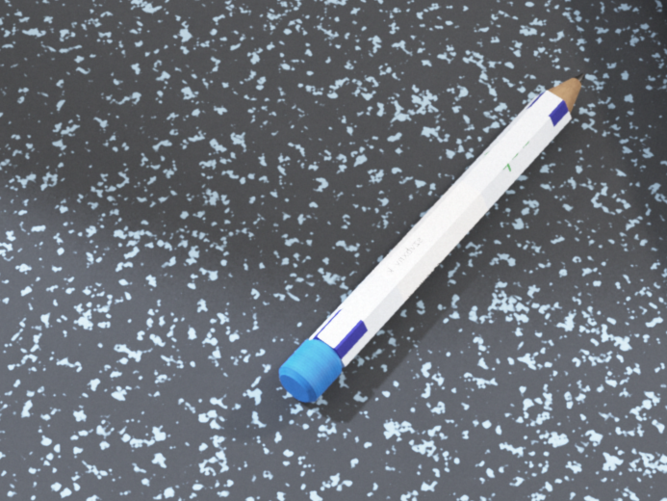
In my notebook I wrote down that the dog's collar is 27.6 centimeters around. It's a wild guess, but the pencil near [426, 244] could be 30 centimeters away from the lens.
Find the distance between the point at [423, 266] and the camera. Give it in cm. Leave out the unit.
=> 31.8
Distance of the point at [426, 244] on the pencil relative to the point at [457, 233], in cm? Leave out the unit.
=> 0.8
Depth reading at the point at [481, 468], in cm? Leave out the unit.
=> 30.3
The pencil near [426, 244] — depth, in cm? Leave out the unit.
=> 31.9
